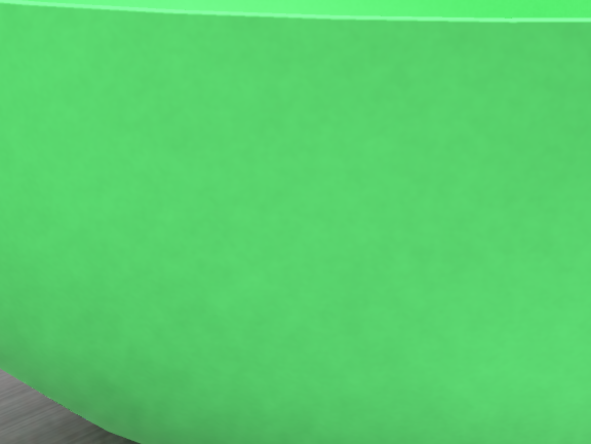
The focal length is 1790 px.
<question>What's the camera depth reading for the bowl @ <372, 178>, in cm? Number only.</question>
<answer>16.8</answer>
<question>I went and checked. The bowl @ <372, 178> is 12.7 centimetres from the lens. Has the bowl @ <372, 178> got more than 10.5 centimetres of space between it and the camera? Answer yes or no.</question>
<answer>Yes.</answer>
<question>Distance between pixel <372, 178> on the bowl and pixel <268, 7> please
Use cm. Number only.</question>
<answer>12.7</answer>
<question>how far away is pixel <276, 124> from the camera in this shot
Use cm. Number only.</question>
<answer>12.6</answer>
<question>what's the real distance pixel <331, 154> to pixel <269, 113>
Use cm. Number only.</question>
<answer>0.5</answer>
